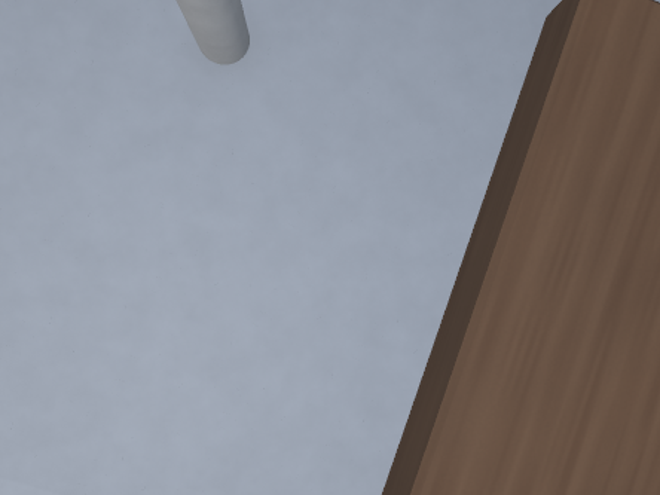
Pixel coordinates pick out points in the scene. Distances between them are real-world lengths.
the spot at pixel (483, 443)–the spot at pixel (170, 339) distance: 85.5cm
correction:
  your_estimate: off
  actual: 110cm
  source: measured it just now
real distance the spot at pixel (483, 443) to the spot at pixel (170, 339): 110cm
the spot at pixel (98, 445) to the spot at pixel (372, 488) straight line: 62.1cm
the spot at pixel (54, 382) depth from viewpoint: 117.1cm
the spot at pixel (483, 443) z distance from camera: 17.3cm
